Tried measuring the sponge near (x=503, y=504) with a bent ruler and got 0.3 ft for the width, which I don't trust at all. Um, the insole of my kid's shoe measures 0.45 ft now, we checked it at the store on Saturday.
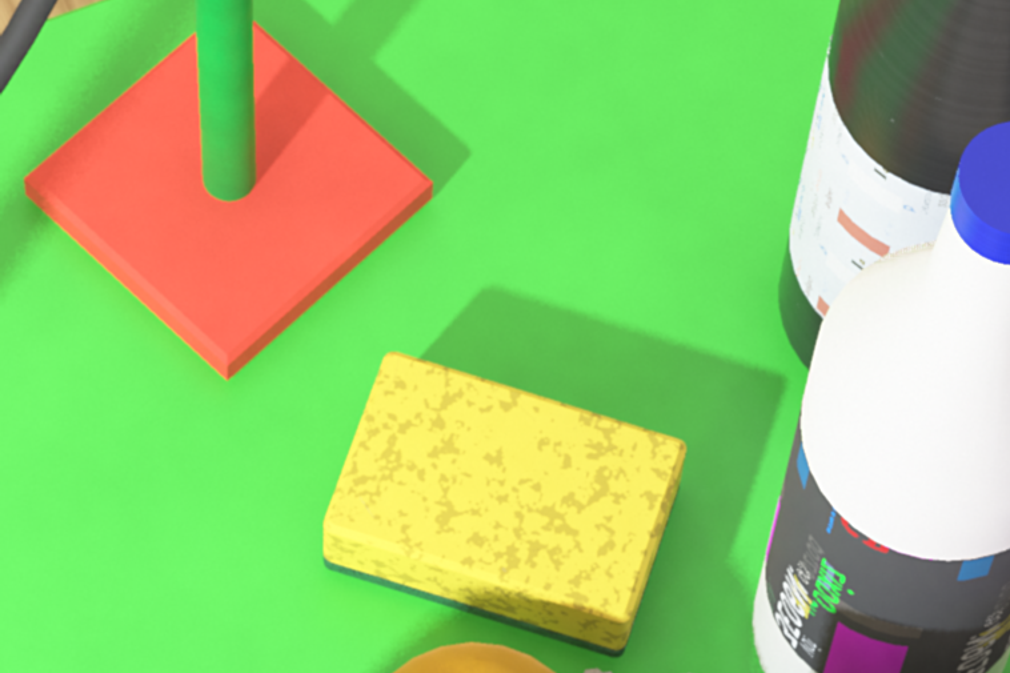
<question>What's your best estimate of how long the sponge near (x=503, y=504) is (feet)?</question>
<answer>~0.3 ft.</answer>
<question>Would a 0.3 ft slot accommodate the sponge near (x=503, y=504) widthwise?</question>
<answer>Yes.</answer>
